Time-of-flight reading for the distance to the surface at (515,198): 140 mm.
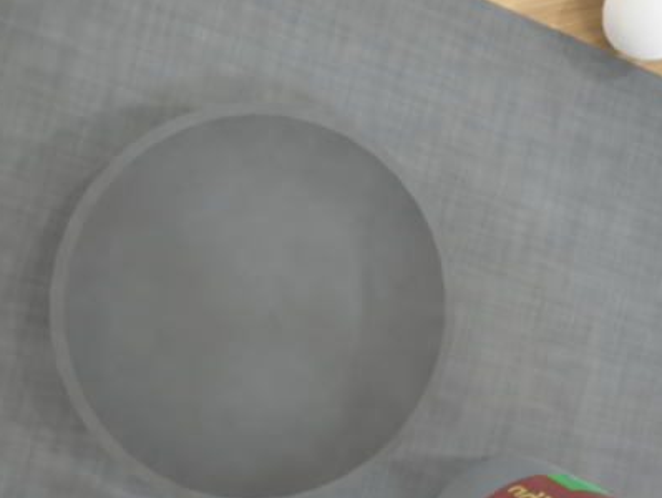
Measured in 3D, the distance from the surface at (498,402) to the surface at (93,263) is 110 mm.
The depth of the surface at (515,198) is 140 mm.
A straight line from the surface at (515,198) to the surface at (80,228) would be 110 mm long.
